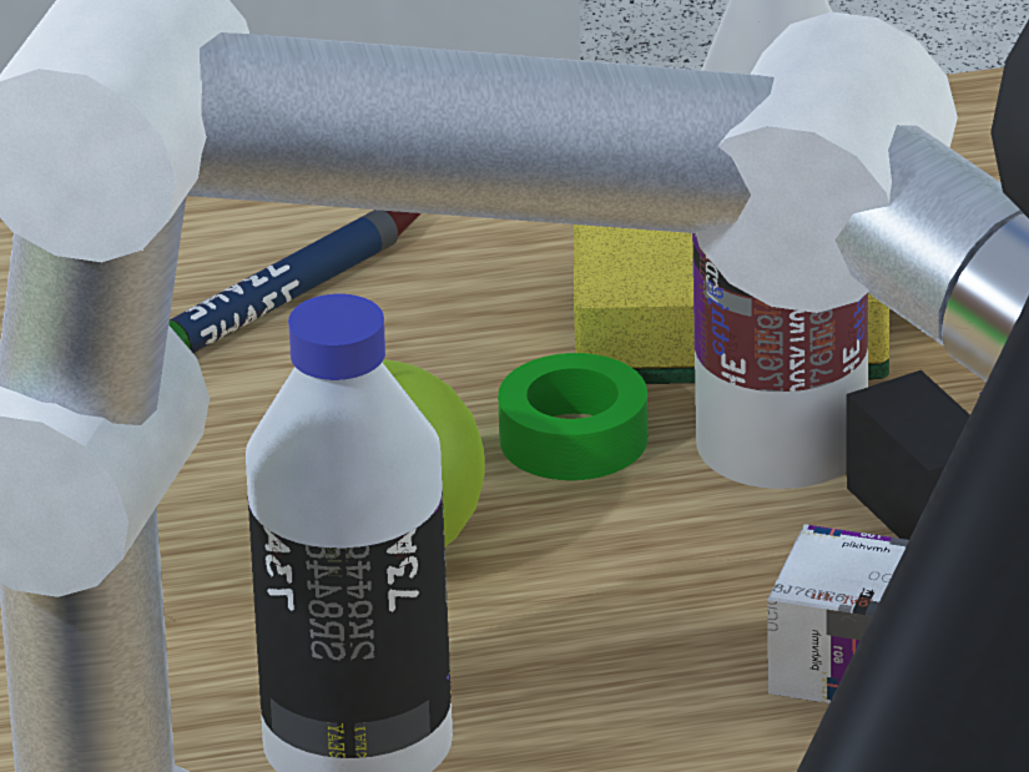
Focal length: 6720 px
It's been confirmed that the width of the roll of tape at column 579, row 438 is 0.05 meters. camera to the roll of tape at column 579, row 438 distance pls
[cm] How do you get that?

True span = 5.0 cm (given)
Opposite edges: (499, 416), (646, 416)
Span in pixels = 646 - 499 = 147 px
Distance = focal length × true span / span in pixels = 6720 × 5.0 / 147 = 228.6 cm
